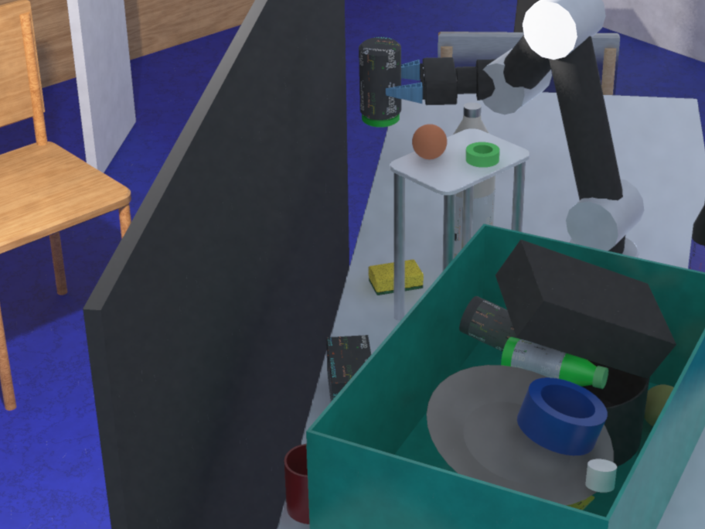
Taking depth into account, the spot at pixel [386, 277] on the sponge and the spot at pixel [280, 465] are 1.5 feet apart.
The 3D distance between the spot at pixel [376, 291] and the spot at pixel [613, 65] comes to 3.7 feet.
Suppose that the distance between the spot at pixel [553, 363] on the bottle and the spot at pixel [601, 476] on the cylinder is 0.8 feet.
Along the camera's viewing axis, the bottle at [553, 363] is 6.8 feet out.
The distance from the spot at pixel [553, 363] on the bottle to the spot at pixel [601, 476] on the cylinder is 0.8 feet.
